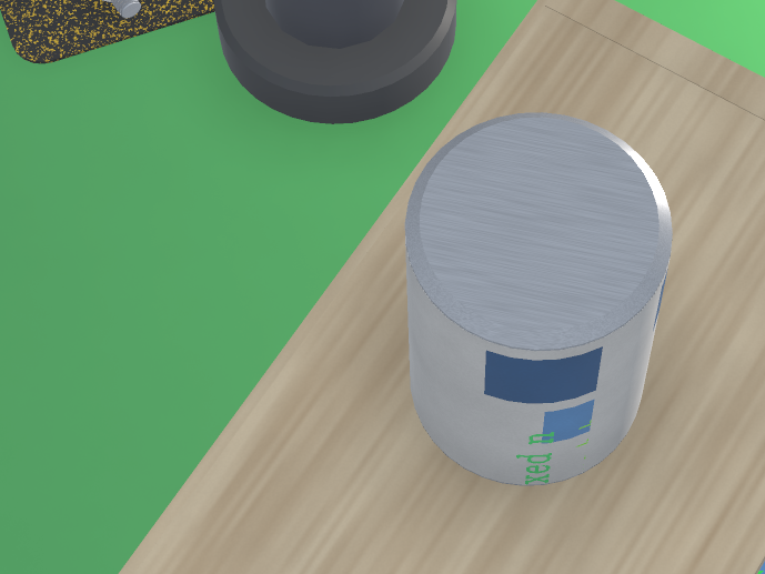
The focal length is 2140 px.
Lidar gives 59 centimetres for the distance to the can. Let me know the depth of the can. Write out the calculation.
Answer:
Distance: about 59.0 cm, as given
Answer: 59.0 cm
